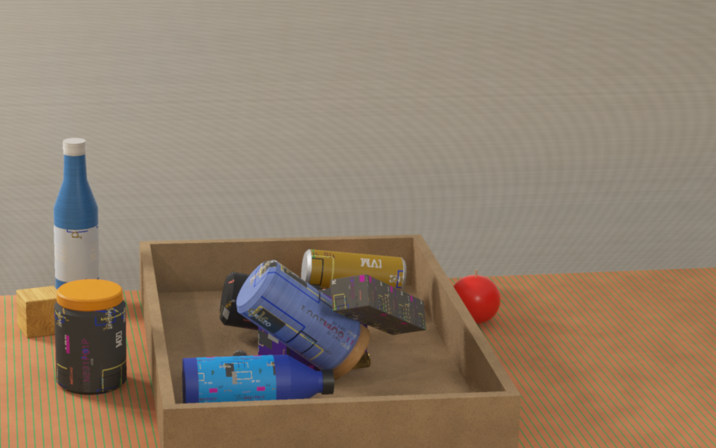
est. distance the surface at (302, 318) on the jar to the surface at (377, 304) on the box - 0.09 m
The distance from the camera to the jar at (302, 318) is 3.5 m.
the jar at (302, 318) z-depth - 3.5 m
